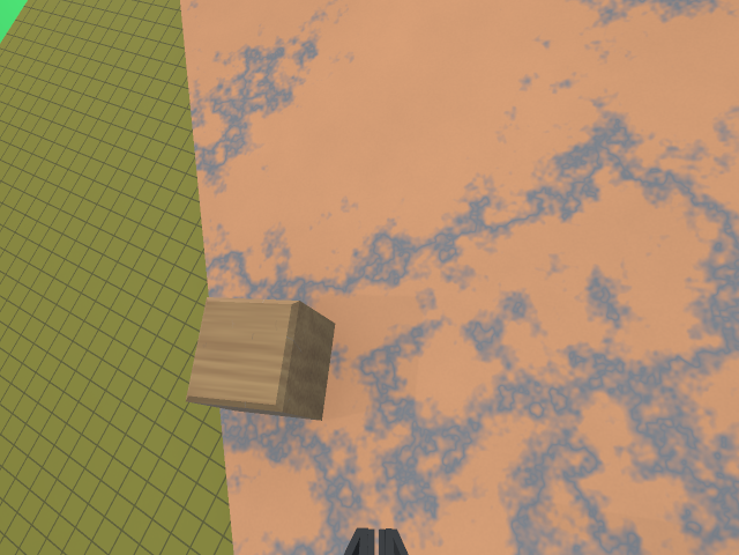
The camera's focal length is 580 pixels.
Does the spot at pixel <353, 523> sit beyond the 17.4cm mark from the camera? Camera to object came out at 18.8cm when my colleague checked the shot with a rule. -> yes
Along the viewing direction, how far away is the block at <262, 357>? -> That's 17.8cm.
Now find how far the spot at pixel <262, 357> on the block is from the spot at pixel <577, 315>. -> I get 10cm.
